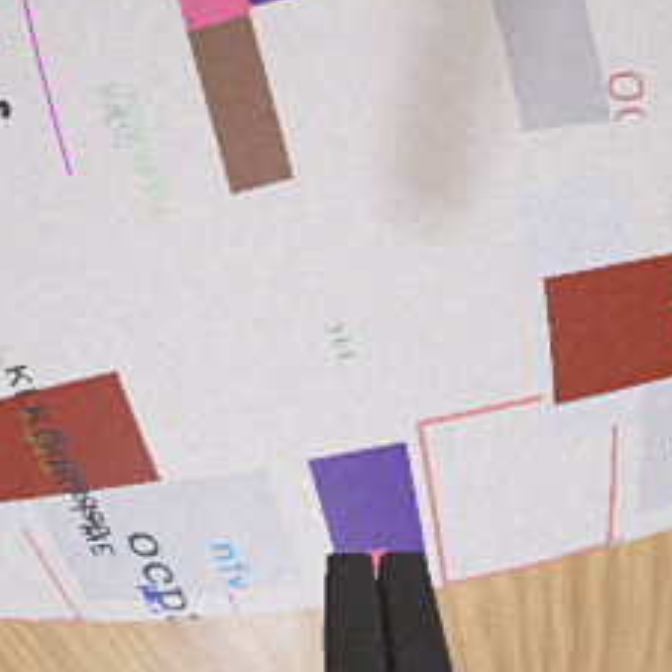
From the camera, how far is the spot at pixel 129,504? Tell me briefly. The distance from the camera to the spot at pixel 129,504 is 14 cm.
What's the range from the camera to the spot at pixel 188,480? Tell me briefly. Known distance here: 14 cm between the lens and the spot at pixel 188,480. Seen from the camera, the spot at pixel 188,480 lies at a depth of 14 cm.
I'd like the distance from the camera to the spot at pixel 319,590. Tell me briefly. The spot at pixel 319,590 has a depth from the camera of 15 cm.
